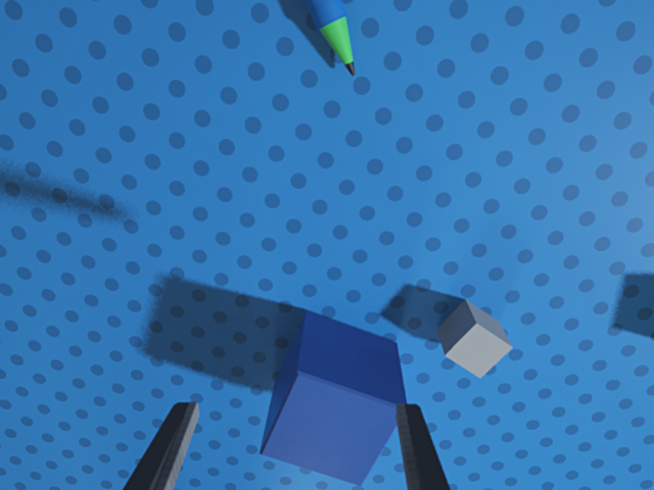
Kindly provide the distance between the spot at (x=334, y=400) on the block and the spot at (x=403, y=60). About 121 millimetres.
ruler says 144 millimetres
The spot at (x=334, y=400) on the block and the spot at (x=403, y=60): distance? According to the information above, 144 millimetres.
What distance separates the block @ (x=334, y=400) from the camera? 201 millimetres from the camera.
